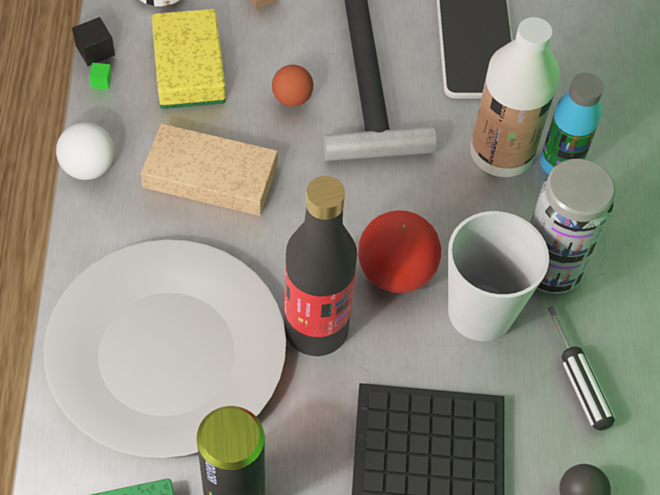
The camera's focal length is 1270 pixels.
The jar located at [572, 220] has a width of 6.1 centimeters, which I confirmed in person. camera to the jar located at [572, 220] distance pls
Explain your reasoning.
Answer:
Real size = 6.1 cm (from the question)
Endpoints: (532, 214), (600, 237)
Size in the image = sqrt((600 - 532)**2 + (237 - 214)**2) = 72 px
Depth = focal length * real size / size in the image = 1270 * 6.1 / 72 = 107.6 cm
